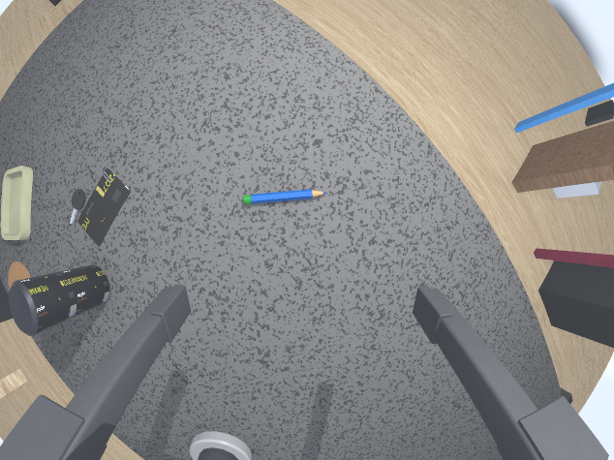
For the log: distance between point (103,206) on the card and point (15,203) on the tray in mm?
About 228 mm.
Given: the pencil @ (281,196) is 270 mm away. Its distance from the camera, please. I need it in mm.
270 mm, as you mentioned.
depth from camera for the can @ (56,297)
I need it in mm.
162 mm from the camera.
